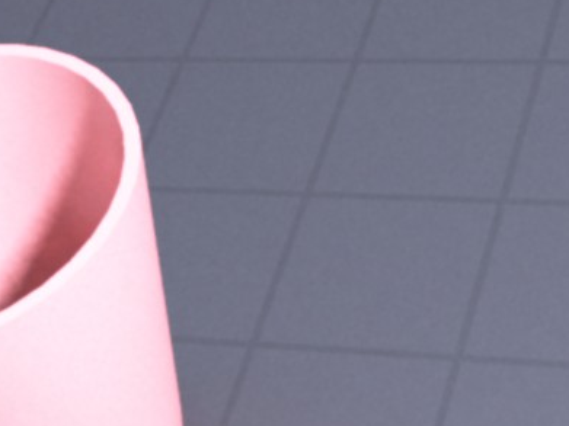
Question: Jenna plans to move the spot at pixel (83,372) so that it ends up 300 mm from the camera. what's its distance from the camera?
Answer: Maybe 412 mm.

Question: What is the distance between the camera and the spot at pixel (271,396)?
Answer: Its depth is about 472 mm.

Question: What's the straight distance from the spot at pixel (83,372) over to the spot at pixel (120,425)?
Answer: approx 25 mm

